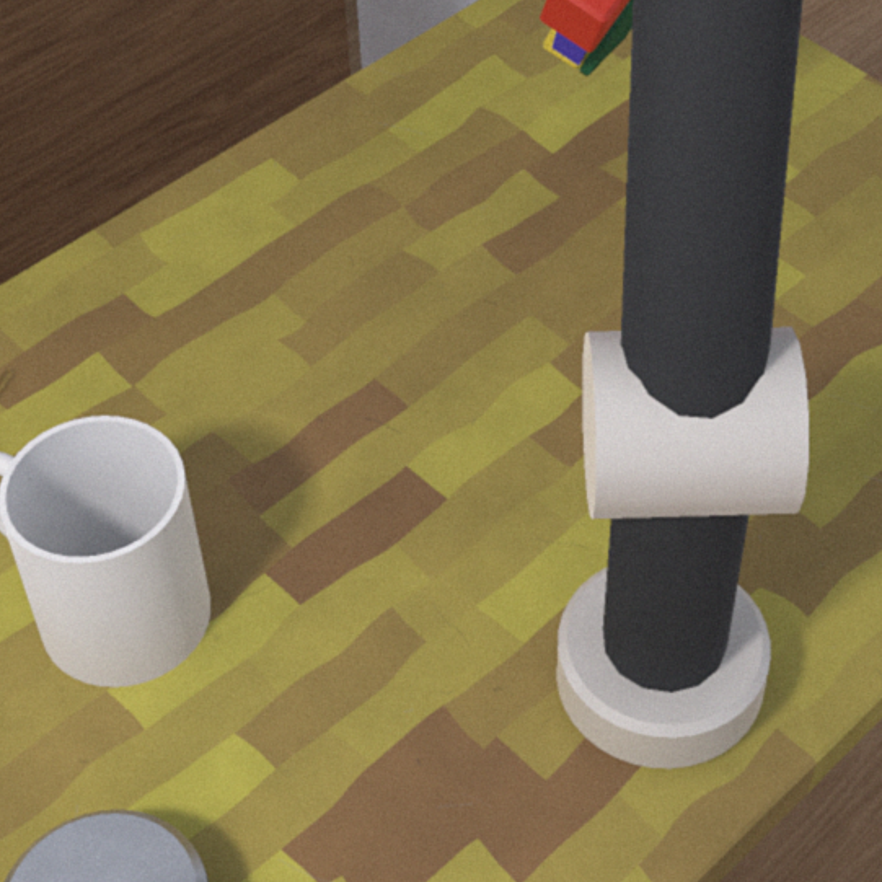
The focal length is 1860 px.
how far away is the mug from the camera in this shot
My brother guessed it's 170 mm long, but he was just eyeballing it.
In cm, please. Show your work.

True size ~ 12.3 cm
Opposite edges: (59, 426), (151, 679)
Apparent size = sqrt((151 - 59)**2 + (679 - 426)**2) = 269 px
Distance from the camera = focal length * true size / apparent size = 1860 * 12.3 / 269 = 85.0 cm
